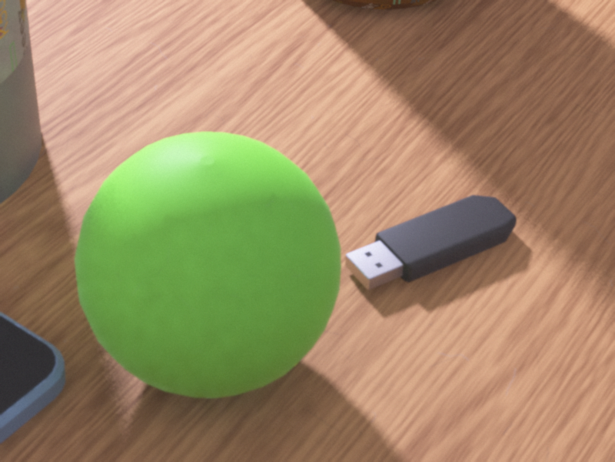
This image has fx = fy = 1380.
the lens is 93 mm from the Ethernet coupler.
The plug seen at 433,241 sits 396 mm from the camera.
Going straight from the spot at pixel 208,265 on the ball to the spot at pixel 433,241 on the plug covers 101 mm.
